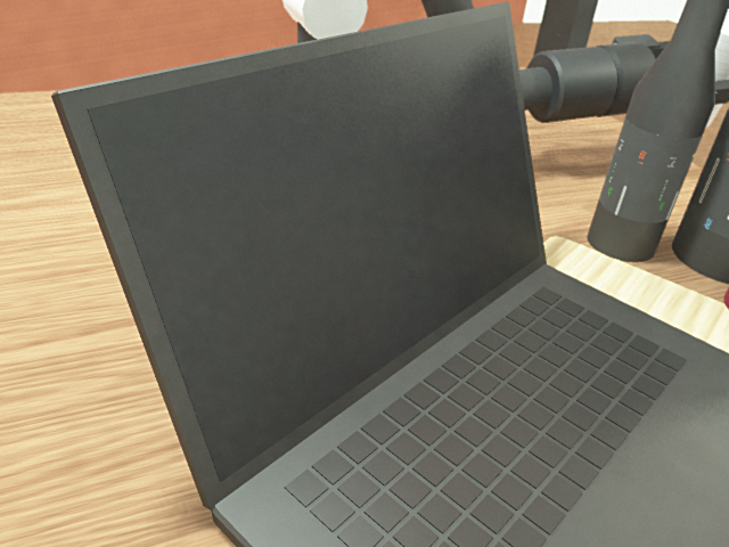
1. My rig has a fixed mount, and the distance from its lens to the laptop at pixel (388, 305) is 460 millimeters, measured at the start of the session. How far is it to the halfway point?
230 millimeters
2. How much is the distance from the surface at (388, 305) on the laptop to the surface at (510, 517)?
around 162 millimeters
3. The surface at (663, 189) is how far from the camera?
around 604 millimeters
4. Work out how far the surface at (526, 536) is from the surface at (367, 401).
around 136 millimeters
